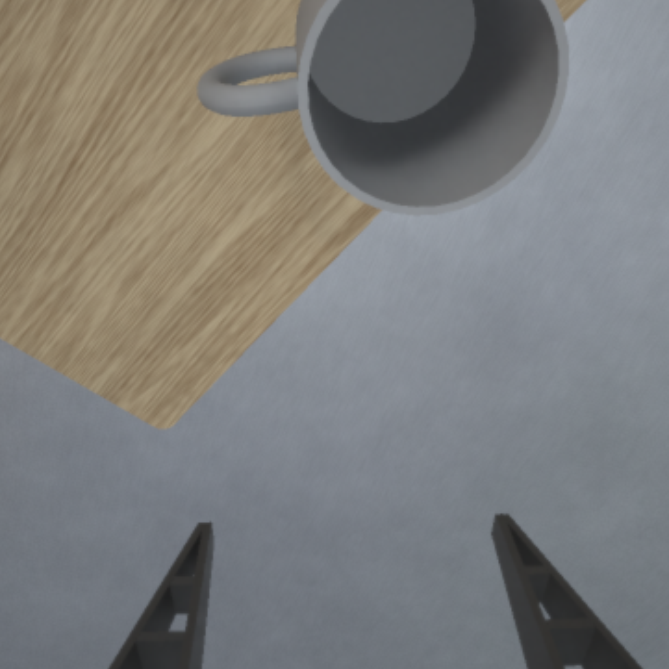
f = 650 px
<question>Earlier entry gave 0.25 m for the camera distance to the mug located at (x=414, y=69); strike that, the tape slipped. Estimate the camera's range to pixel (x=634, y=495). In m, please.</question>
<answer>0.45</answer>
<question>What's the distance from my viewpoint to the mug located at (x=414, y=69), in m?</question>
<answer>0.29</answer>
